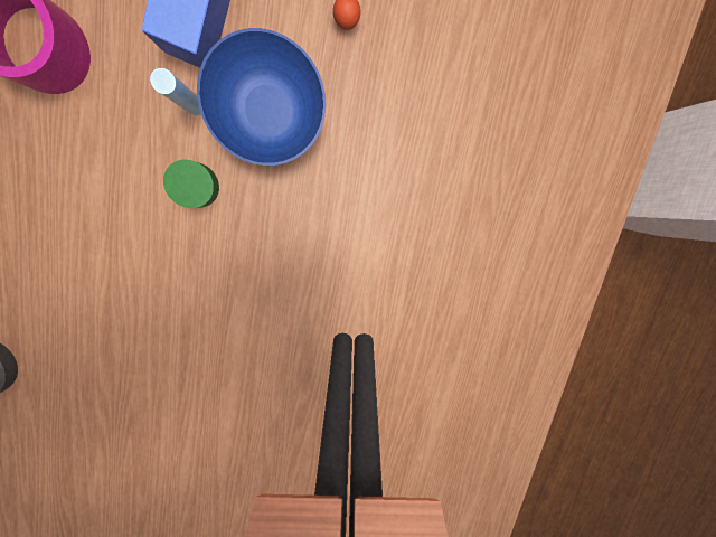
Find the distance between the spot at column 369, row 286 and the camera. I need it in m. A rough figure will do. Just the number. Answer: 0.44
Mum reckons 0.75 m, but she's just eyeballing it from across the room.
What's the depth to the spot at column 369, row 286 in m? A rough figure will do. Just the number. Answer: 0.44
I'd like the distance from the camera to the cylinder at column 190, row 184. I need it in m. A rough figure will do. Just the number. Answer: 0.36
